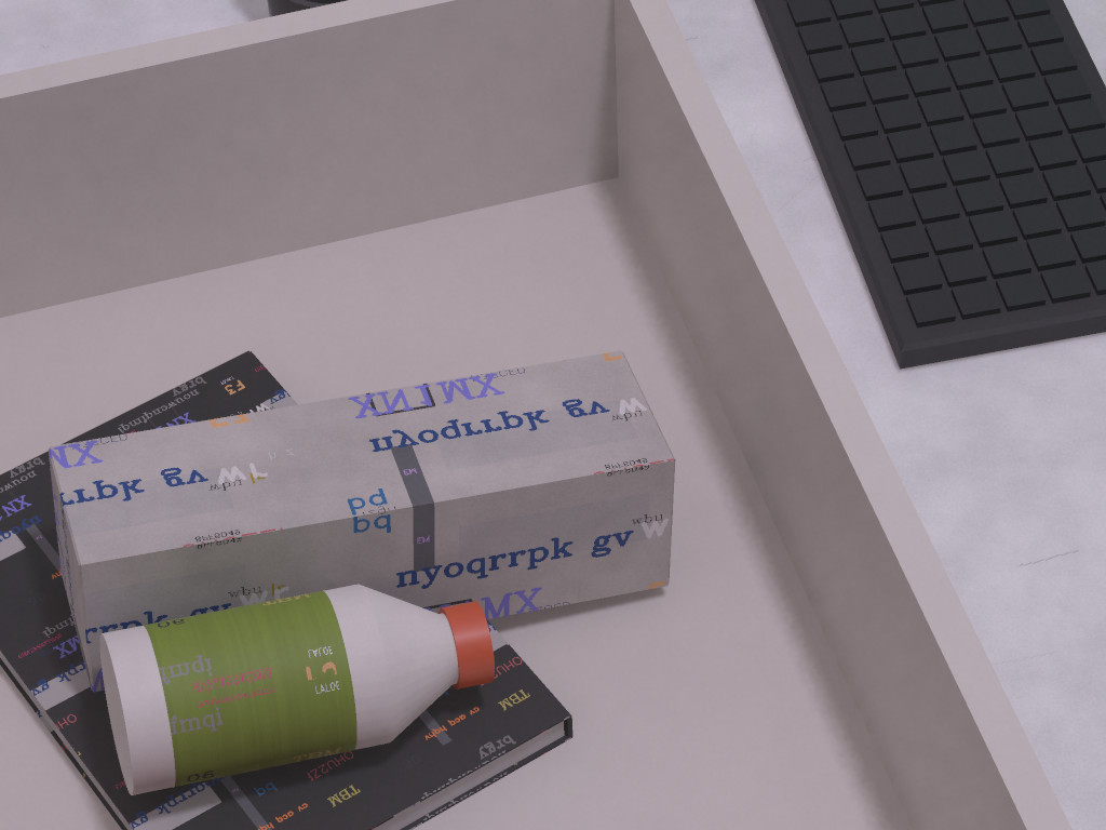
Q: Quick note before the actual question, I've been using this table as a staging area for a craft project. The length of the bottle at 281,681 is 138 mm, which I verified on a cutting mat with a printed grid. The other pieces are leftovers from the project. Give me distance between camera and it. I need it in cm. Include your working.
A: True span = 13.8 cm (given)
Edges: (109, 716), (490, 639)
Apparent span = sqrt((490 - 109)^2 + (716 - 639)^2) = 389 px
Focal length ≈ 3350 px
Distance = focal length * true span / apparent span = 3350 * 13.8 / 389 = 118.8 cm
